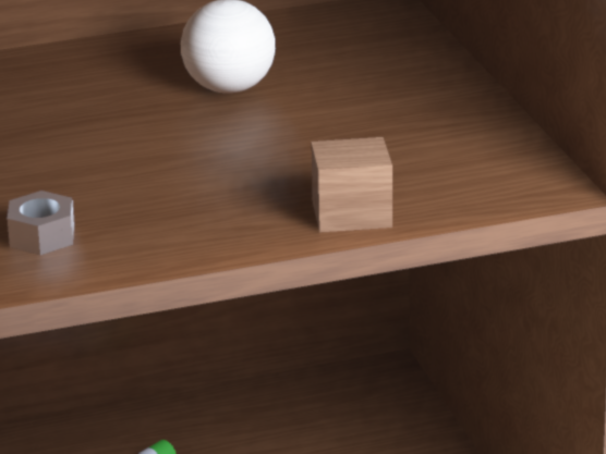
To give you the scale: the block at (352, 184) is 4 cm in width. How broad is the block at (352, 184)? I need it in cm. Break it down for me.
True span = 4.0 cm, as given
Answer: 4.0 cm
